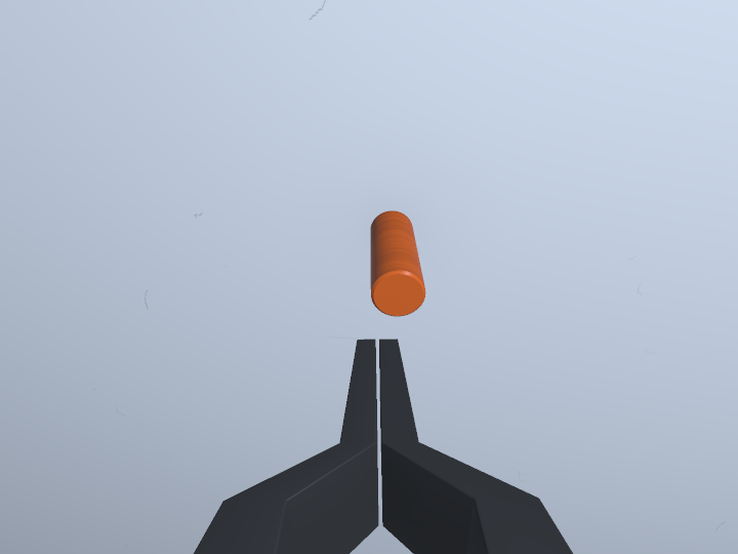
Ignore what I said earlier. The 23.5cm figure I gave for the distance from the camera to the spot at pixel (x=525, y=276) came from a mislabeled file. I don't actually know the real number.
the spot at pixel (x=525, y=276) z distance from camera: 18.8cm
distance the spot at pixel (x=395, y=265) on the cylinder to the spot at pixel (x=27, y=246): 15.2cm
